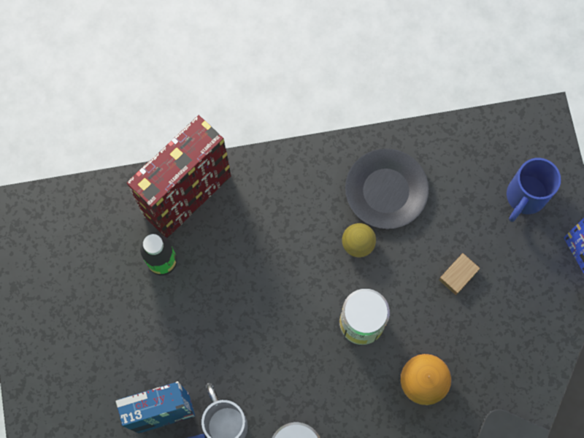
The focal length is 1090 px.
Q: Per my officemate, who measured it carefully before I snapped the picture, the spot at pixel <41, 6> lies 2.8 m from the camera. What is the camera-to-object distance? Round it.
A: 2.8 m
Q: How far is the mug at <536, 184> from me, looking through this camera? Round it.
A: 1.9 m
